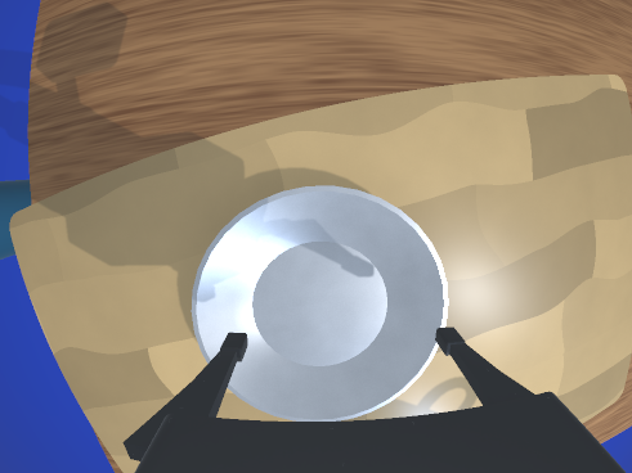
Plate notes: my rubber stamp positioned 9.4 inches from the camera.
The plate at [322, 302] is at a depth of 8.2 inches.
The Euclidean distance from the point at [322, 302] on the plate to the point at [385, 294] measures 1.6 inches.
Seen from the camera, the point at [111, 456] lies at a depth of 9.2 inches.
